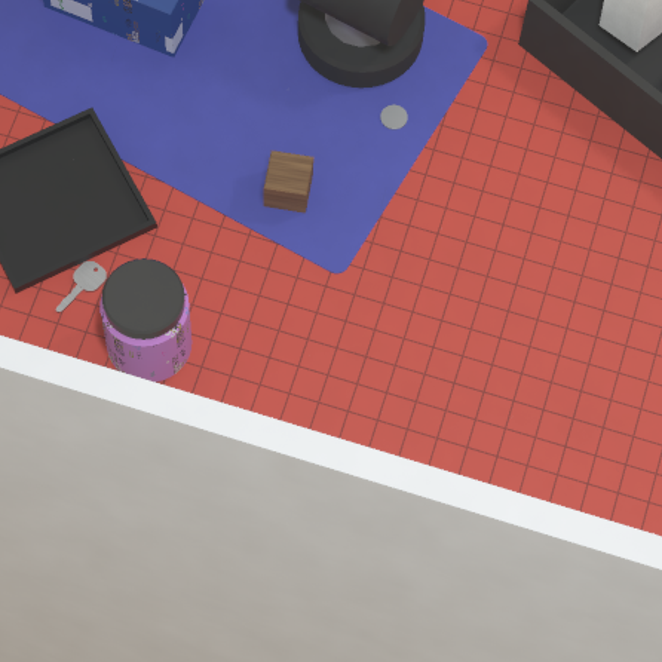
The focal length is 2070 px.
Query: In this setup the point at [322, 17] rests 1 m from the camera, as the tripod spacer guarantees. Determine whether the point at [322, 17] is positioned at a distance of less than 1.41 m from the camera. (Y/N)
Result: Y
